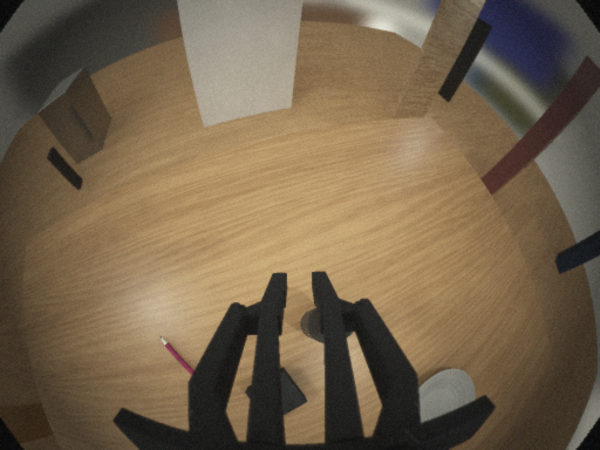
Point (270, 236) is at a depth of 0.375m.
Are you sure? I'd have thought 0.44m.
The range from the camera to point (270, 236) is 0.375m.
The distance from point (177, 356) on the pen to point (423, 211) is 0.543m.
